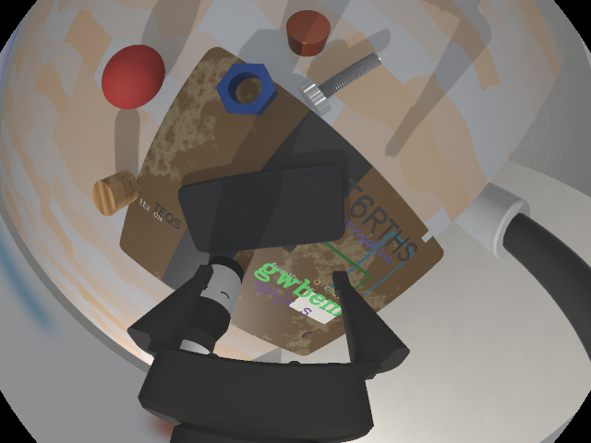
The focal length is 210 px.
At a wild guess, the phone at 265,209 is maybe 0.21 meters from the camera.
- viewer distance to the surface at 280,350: 1.703 meters
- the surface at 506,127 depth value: 0.139 meters
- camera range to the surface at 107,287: 0.253 meters
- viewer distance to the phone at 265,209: 0.179 meters
